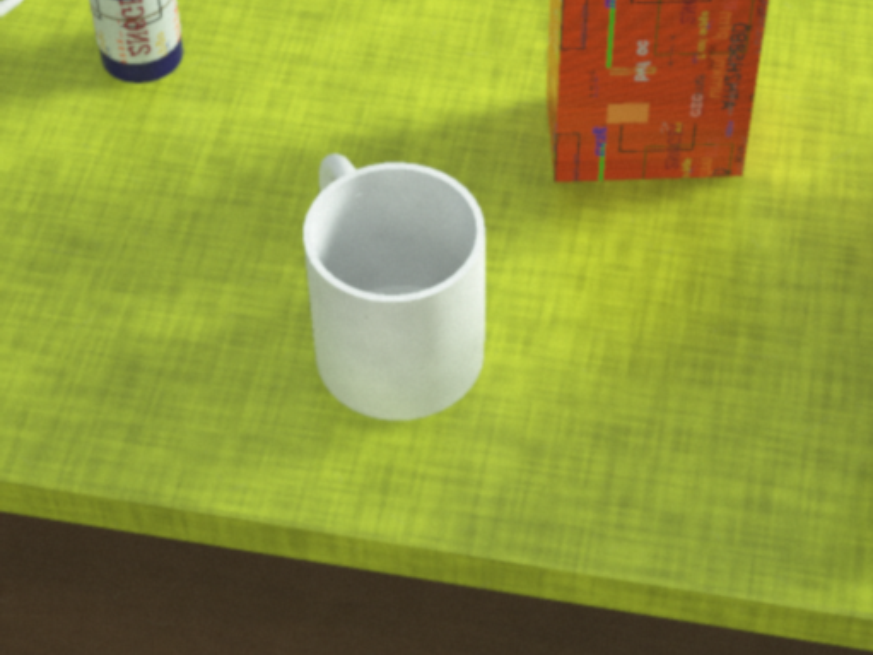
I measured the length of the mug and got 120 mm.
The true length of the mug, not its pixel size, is 120 mm.
